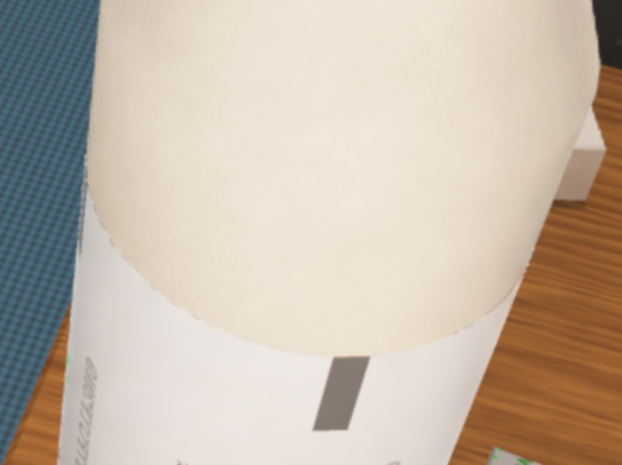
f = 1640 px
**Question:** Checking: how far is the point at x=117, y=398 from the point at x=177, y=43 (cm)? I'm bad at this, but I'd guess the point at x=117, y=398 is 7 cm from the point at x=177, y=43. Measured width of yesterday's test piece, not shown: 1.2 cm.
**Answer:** 7.8 cm

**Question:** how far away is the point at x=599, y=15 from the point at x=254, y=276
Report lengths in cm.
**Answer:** 41.2 cm

